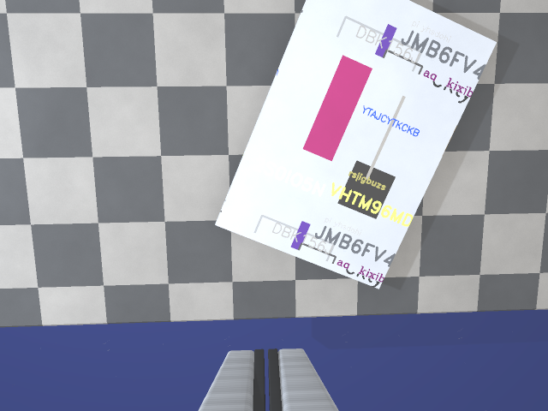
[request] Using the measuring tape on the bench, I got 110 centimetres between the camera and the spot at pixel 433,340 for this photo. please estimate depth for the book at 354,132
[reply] 31.4 centimetres
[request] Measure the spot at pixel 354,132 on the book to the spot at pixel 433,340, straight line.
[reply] 93 centimetres
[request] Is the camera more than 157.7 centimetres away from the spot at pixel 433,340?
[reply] No
